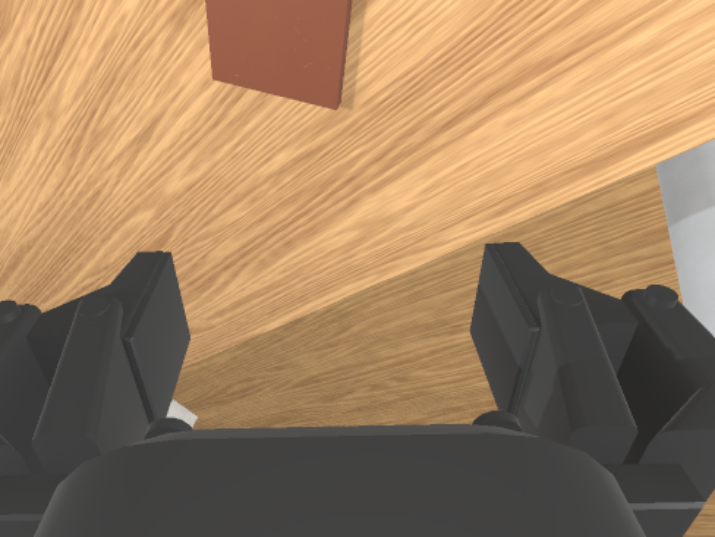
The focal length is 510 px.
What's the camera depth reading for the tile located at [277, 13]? 230 mm.
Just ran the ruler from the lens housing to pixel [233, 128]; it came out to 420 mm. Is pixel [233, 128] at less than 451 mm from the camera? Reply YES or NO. YES.
